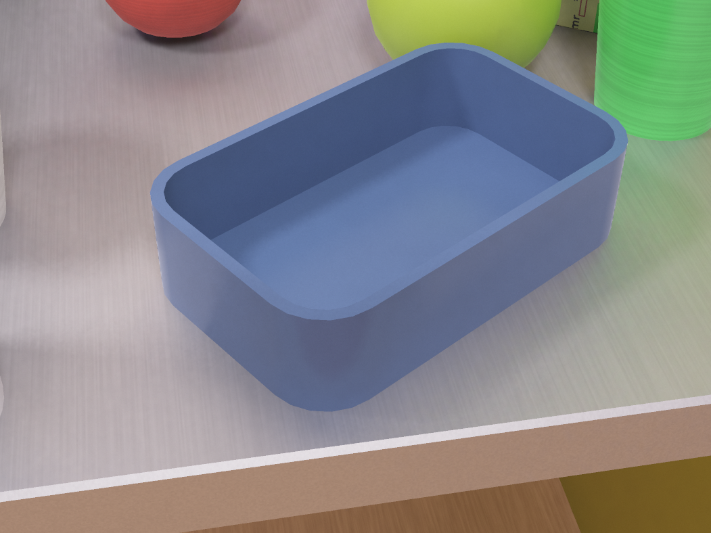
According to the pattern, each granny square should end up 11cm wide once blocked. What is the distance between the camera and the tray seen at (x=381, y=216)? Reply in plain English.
42cm.
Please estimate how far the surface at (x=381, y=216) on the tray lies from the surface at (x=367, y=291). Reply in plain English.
Close to 4cm.
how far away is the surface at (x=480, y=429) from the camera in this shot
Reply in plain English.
I'd say 35cm.
